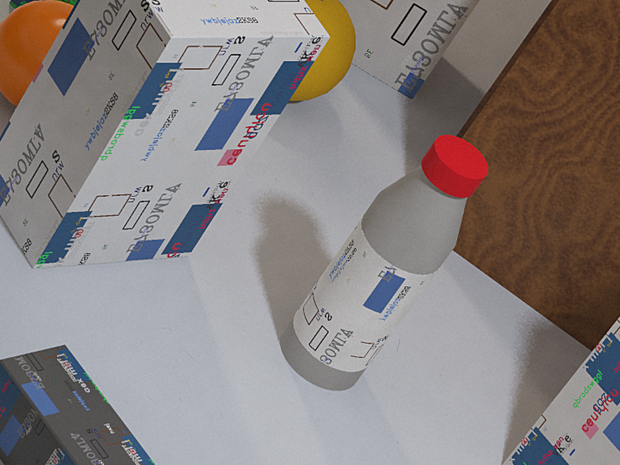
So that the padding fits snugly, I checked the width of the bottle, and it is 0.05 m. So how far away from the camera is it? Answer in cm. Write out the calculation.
Real size ≈ 5.0 cm, as given
Edge pixels: (350, 234), (424, 287)
Size in pixels = √((424 - 350)² + (287 - 234)²) = 91 px
Focal length ≈ 2720 px
Depth = focal length · real size / size in pixels = 2720 · 5.0 / 91 = 149.5 cm
